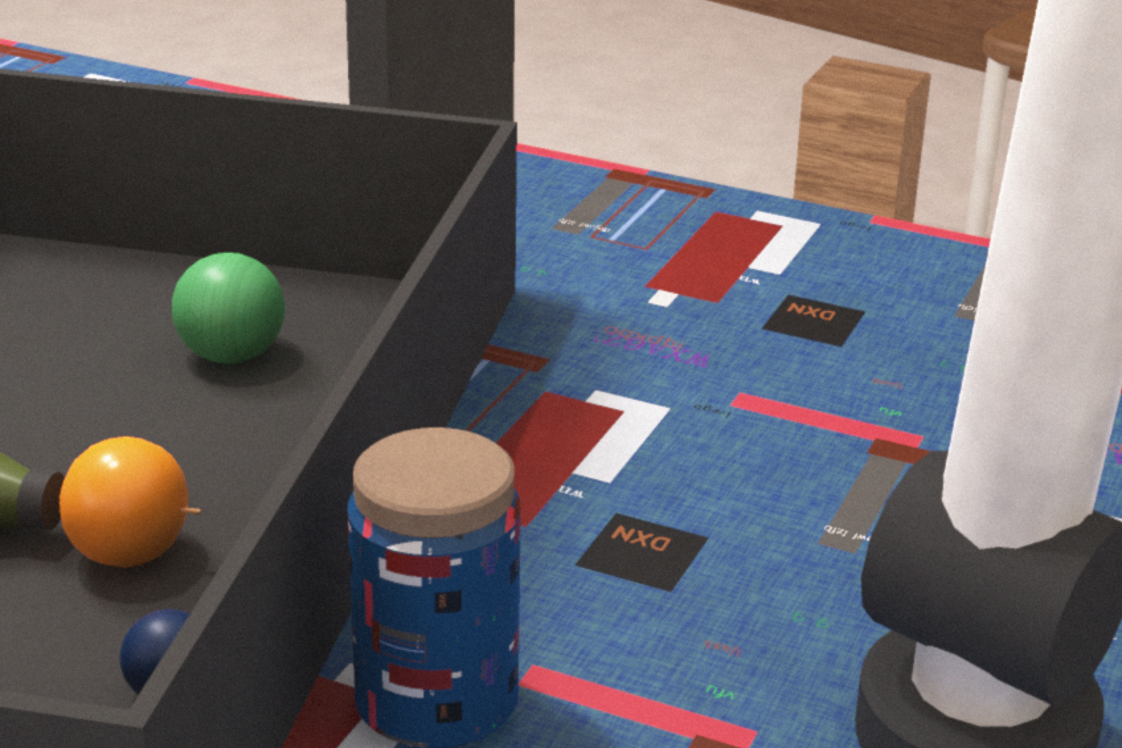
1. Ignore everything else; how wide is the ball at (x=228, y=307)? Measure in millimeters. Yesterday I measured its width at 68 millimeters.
It's 68 mm.
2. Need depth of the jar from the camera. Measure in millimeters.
859 mm.
